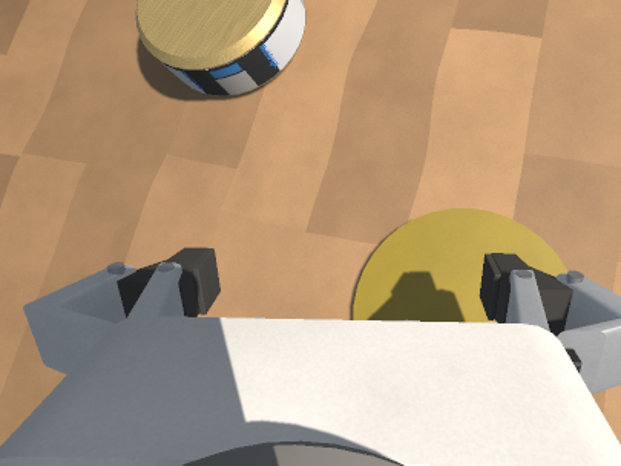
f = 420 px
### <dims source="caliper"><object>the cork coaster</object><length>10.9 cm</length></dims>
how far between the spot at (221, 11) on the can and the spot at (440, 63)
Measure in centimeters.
11.3

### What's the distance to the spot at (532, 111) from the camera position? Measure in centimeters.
18.9

